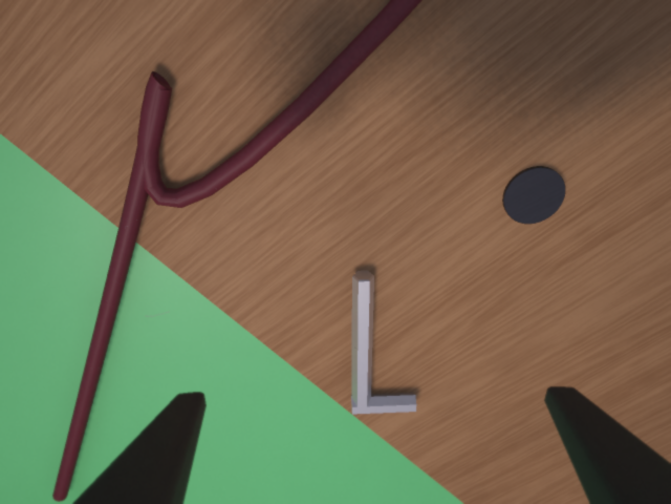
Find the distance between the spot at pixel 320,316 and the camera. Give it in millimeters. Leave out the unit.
205
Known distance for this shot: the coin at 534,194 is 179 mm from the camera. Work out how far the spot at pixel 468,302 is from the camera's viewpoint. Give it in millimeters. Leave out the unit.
204
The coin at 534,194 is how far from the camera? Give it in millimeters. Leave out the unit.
179
